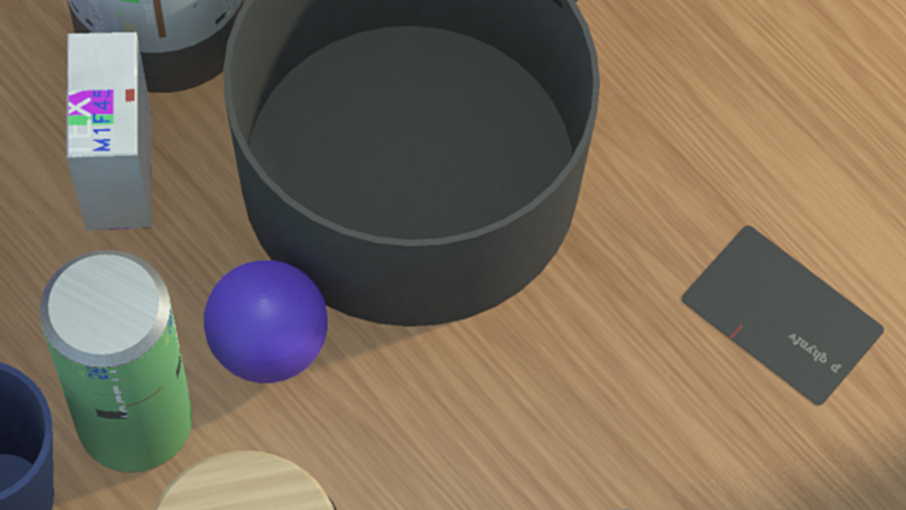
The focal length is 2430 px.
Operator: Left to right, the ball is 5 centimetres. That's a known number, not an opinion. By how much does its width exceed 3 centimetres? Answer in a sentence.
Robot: Going by the figure you gave, it's 2 centimetres.
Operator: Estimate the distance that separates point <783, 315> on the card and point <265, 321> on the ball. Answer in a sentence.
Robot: It comes to 23 centimetres.
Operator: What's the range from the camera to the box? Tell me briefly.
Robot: 99 centimetres.
